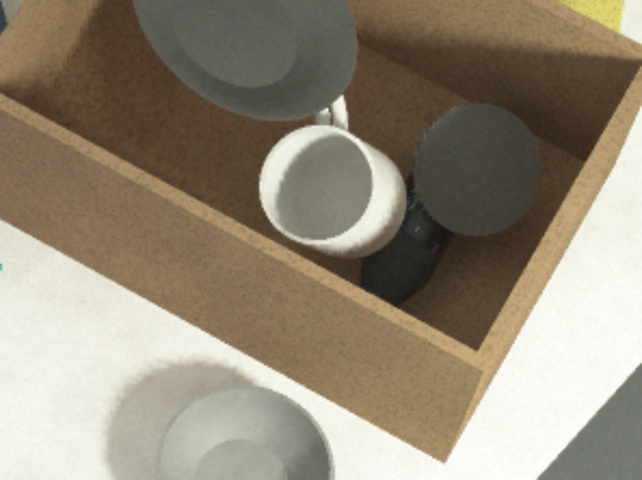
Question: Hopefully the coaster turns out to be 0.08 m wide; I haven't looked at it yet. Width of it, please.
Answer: 0.09 m.

